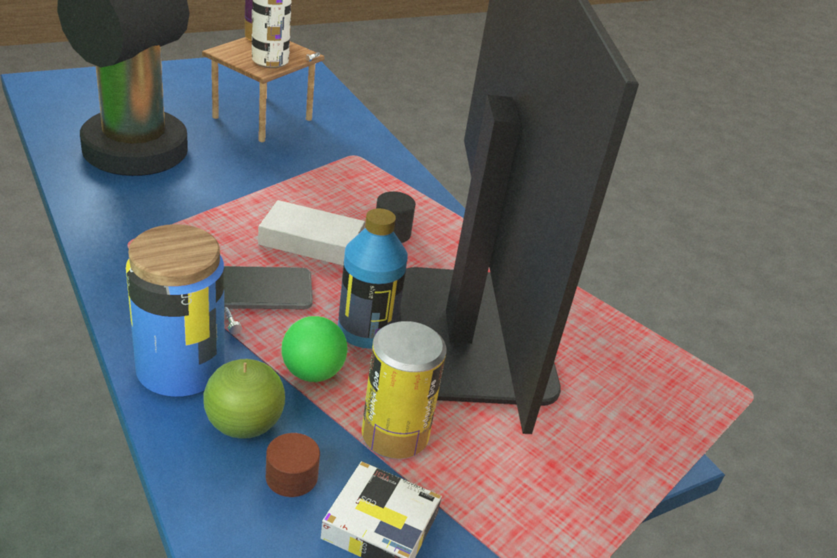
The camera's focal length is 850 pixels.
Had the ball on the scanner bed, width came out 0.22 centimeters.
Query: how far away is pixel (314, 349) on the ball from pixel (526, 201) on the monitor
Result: 25.4 centimeters.
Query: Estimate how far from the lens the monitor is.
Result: 74.8 centimeters.
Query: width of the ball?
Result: 0.22 centimeters can't be right. It looks like about 6.4 centimeters.
